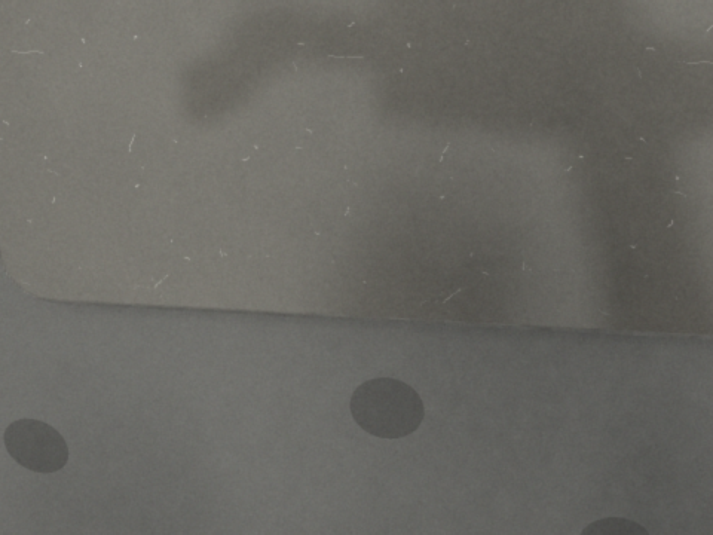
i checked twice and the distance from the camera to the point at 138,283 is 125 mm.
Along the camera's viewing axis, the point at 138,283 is 125 mm out.
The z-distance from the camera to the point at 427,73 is 106 mm.
